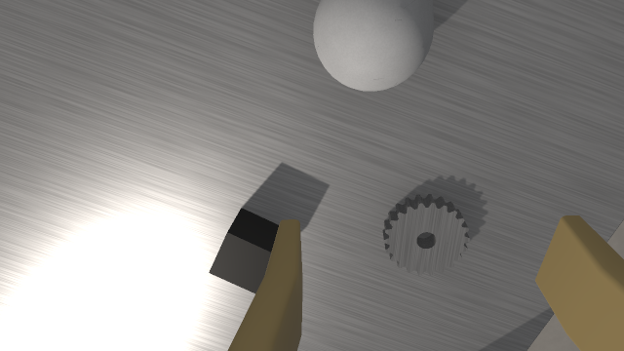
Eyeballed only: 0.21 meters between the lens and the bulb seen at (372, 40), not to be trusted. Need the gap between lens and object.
0.179 meters

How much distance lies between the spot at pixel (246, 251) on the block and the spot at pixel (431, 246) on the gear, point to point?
0.117 meters

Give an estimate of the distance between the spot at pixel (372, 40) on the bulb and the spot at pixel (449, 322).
0.218 meters

